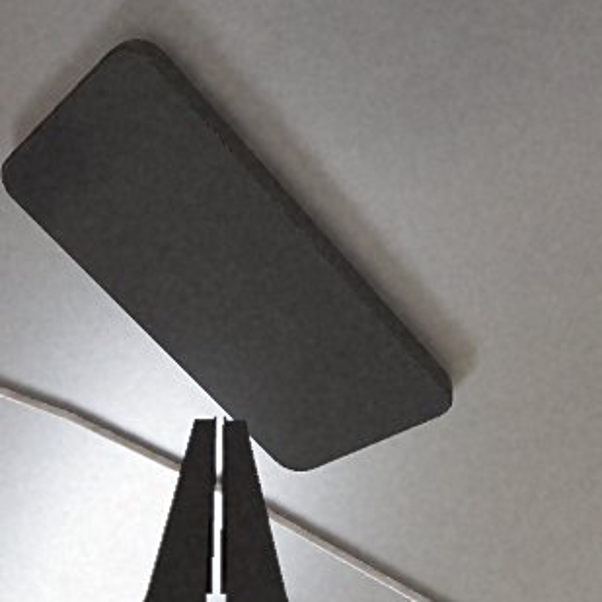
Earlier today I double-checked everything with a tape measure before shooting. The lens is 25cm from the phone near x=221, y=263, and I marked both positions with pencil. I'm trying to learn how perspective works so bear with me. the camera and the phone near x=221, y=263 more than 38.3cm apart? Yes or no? No
